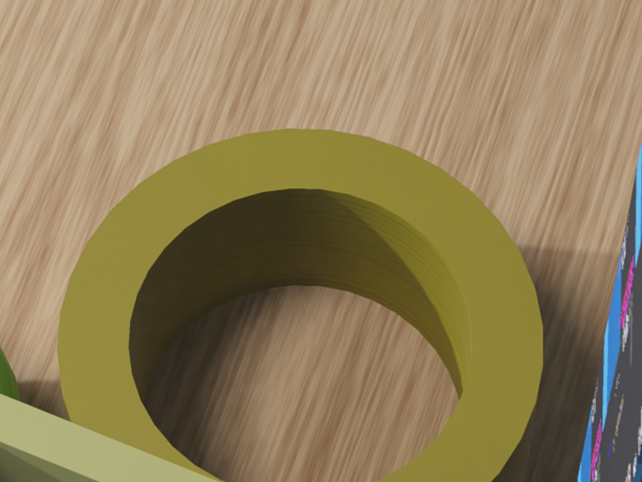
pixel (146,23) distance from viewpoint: 30.2 inches
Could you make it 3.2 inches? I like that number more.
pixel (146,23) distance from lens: 30.2 inches
